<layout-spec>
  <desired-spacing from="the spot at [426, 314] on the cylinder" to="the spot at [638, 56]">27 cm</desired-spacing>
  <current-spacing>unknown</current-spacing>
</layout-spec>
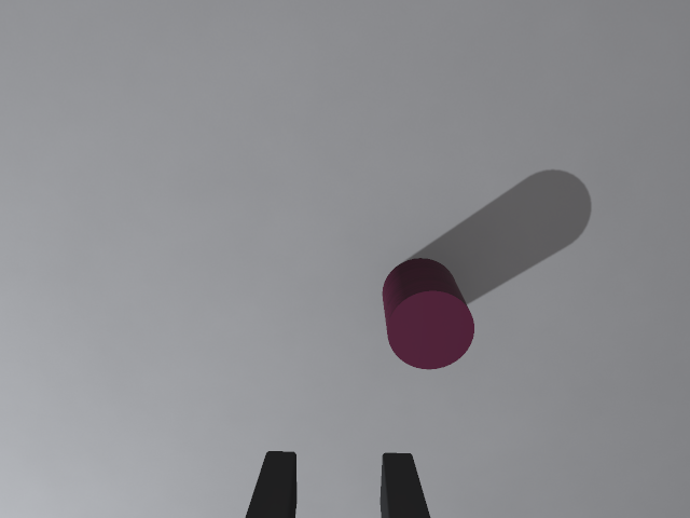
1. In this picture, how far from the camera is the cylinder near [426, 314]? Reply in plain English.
Depth: 20.5 cm.
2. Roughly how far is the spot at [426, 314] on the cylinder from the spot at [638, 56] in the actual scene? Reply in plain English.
Around 12.8 cm, point to point.
